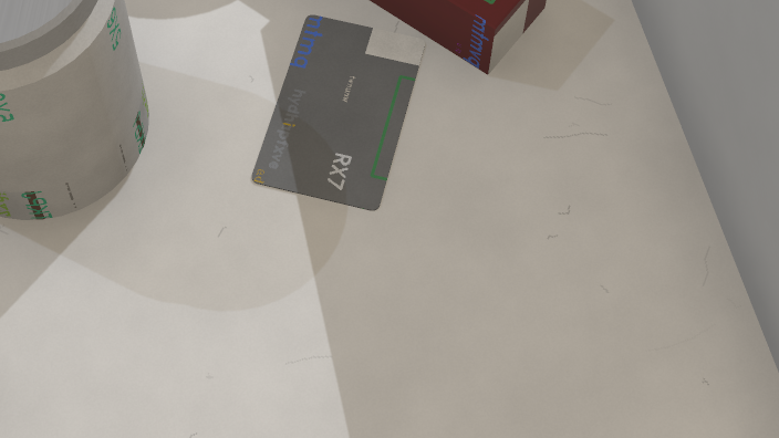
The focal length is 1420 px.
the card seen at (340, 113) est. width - 5.3 cm
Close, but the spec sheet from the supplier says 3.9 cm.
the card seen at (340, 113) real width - 3.9 cm
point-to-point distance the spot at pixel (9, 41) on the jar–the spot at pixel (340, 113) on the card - 12.4 cm
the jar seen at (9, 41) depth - 34.3 cm
